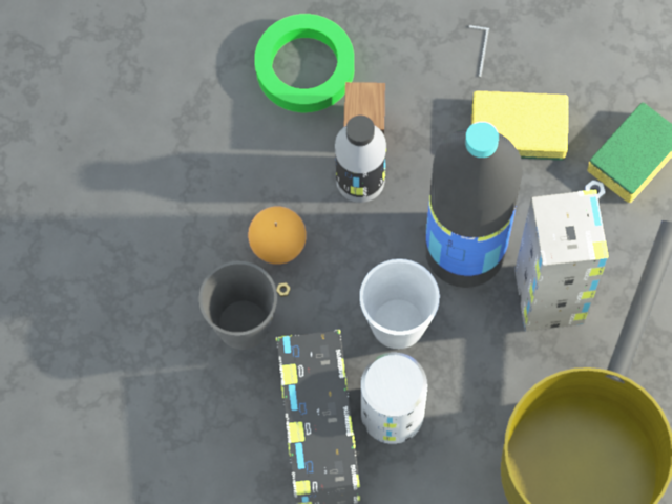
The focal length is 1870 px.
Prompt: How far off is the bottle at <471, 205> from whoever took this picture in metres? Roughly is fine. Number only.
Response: 1.8

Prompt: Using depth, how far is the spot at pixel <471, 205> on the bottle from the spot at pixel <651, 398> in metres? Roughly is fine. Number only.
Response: 0.3

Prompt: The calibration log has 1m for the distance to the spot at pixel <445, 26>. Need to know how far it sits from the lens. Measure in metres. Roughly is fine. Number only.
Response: 1

